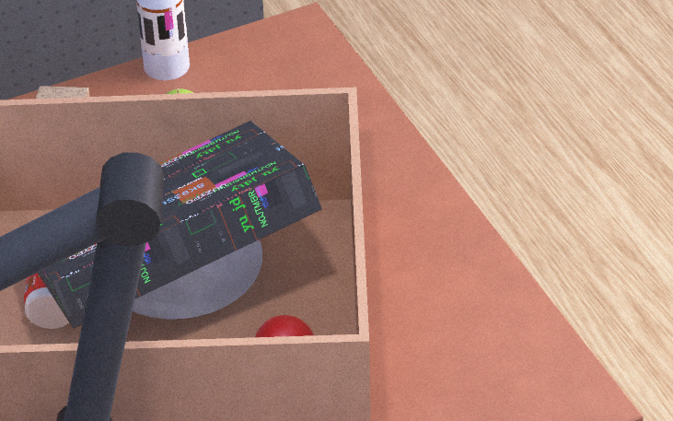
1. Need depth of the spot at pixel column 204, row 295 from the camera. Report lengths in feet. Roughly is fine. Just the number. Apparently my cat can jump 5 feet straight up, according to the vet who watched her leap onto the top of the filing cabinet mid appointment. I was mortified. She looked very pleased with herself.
8
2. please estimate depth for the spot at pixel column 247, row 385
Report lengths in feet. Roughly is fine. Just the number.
7
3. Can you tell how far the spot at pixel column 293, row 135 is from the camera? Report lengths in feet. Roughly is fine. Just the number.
8
